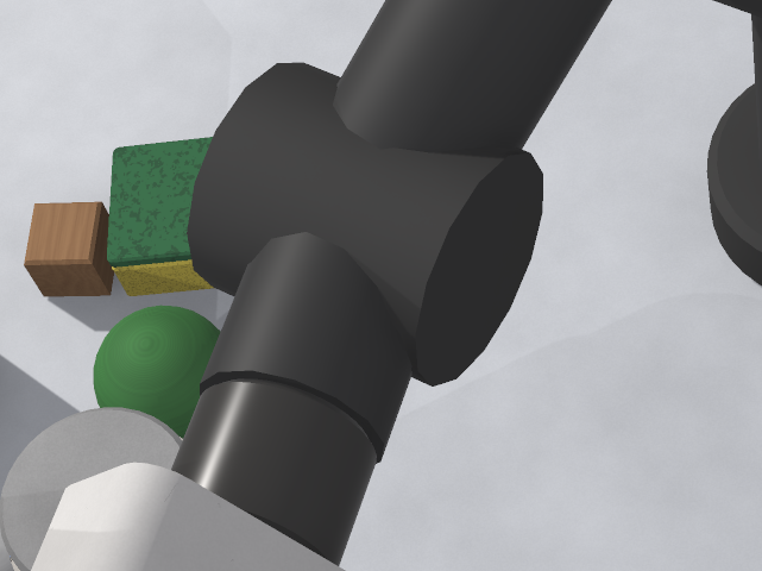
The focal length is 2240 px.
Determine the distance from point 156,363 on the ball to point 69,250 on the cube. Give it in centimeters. 8.8 cm
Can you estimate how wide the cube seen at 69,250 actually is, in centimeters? 3.3 cm
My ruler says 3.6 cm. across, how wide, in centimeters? 3.6 cm
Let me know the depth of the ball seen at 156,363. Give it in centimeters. 93.7 cm
